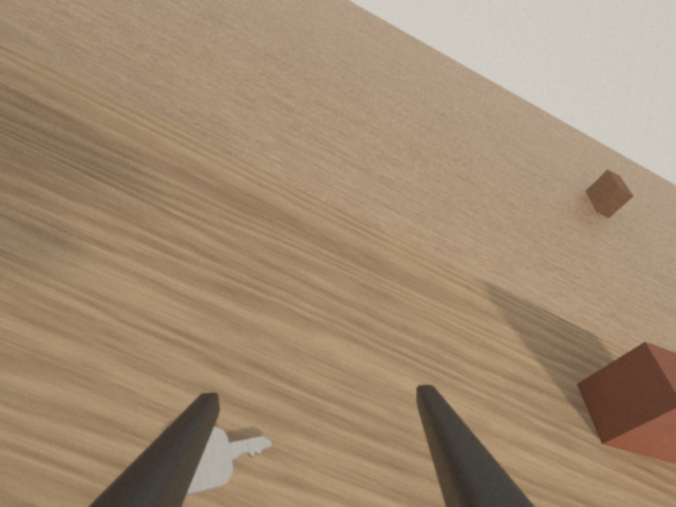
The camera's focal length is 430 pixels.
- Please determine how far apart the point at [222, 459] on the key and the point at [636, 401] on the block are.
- 254 millimeters
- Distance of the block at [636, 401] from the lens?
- It's 271 millimeters away.
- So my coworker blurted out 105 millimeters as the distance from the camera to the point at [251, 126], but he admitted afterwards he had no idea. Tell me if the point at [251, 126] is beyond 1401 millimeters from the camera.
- Yes
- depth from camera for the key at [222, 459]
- 177 millimeters.
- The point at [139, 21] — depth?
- Roughly 2001 millimeters.
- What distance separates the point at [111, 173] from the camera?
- Estimated at 264 millimeters.
